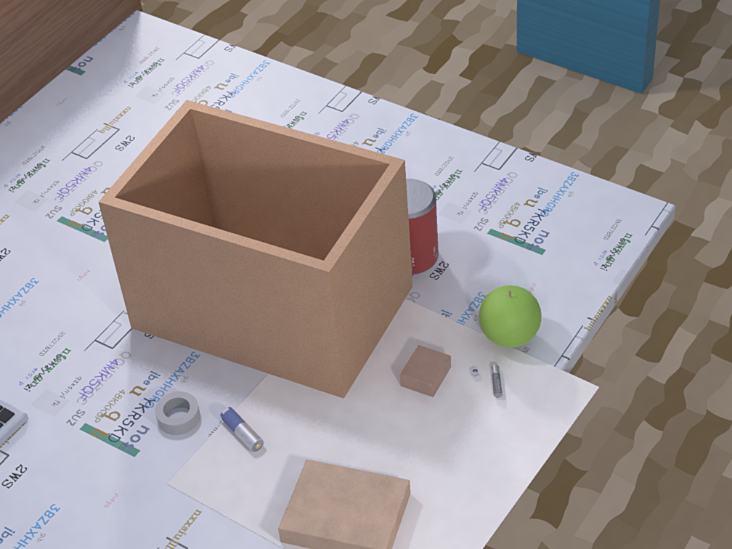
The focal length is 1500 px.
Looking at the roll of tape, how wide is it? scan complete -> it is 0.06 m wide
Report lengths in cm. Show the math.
Actual span = 6.0 cm (your figure)
Answer: 6.0 cm
